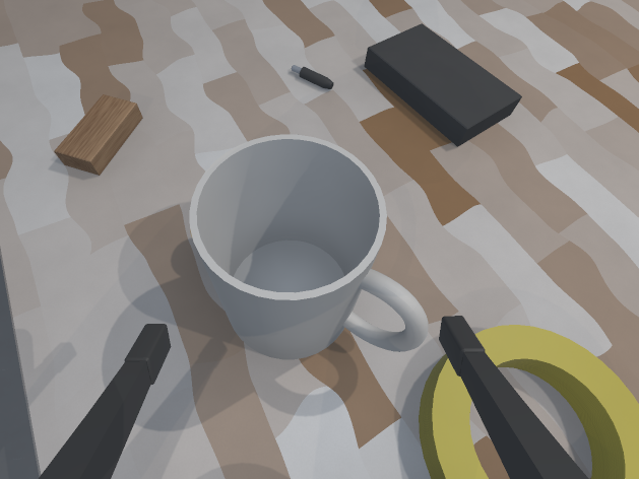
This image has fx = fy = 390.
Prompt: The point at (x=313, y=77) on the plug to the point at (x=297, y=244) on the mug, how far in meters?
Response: They're about 0.168 meters apart.

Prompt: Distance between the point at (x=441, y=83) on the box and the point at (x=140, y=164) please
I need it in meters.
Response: They're about 0.257 meters apart.

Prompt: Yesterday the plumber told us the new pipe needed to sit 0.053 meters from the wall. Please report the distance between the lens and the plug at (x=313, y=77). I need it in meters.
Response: The plug at (x=313, y=77) sits about 0.345 meters away.

